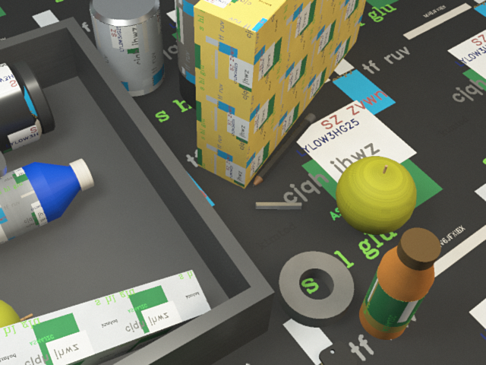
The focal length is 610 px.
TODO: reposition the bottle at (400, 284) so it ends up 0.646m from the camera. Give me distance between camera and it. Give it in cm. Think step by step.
Physical span ≈ 4.1 cm
Endpoints: (376, 271), (425, 295)
Apparent span = √((425 - 376)² + (295 - 271)²) = 55 px
Depth = focal length × physical span / apparent span = 610 × 4.1 / 55 = 45.5 cm
